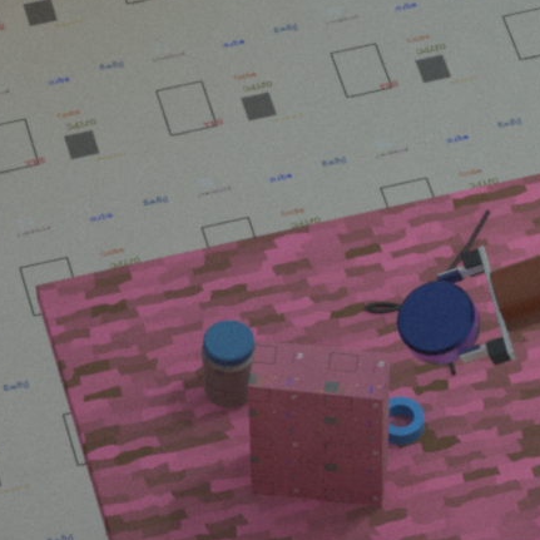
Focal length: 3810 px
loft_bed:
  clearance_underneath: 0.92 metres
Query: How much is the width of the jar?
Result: Roughly 0.06 metres.
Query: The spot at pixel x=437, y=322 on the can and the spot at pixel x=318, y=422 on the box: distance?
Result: Roughly 0.24 metres.
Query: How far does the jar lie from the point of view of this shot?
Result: Roughly 4.31 metres.
